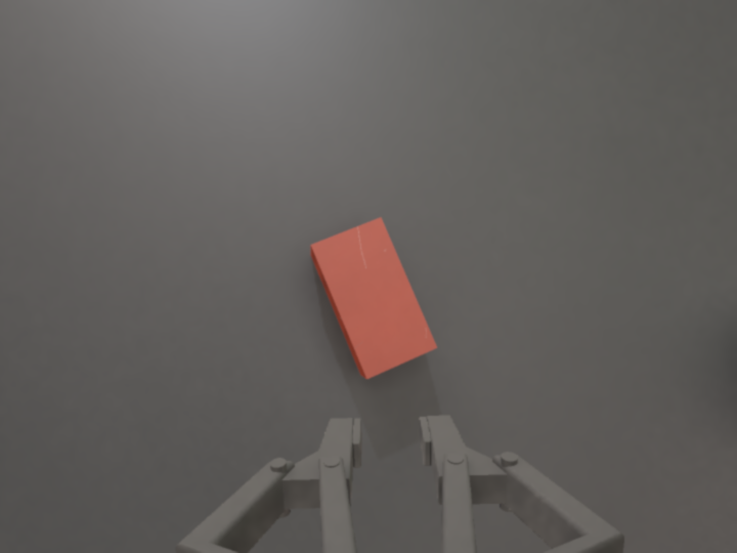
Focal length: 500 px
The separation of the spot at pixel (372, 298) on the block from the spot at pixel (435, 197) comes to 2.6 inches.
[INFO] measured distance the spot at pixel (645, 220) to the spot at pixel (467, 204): 3.6 inches
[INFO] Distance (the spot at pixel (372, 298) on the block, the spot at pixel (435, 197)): 2.6 inches
